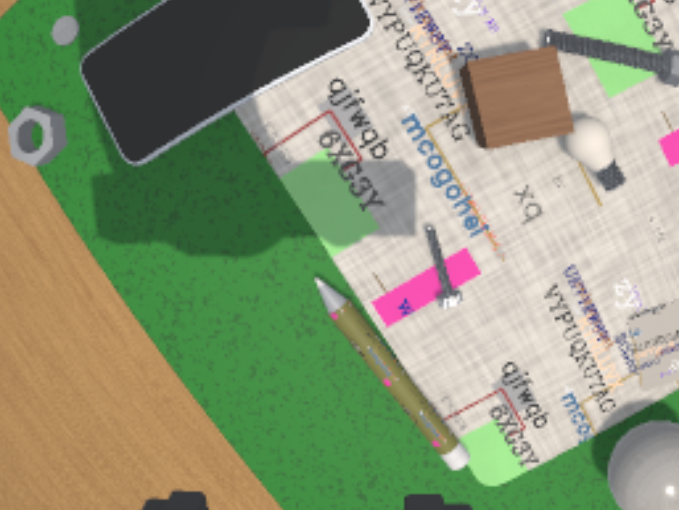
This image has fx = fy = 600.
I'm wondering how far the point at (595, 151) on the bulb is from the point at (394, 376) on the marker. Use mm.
Approx. 168mm.
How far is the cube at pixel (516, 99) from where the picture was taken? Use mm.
Approx. 274mm.
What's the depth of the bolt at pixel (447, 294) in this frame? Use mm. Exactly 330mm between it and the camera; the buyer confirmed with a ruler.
330mm.
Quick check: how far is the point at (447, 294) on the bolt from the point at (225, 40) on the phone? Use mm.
Approx. 186mm.
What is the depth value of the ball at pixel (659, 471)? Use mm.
Approx. 289mm.
